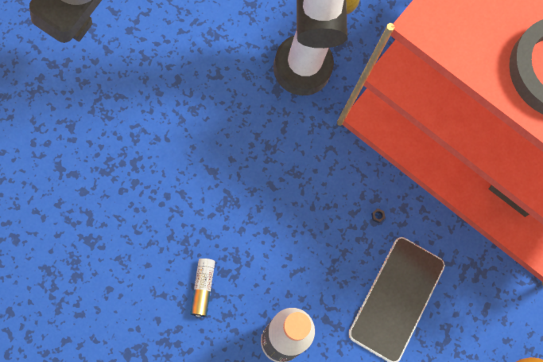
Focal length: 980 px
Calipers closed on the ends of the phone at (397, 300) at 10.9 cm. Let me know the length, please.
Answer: 10.9 cm.
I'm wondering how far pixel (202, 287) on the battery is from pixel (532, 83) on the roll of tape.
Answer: 35.7 cm.
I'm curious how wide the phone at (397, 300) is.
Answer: 5.3 cm.
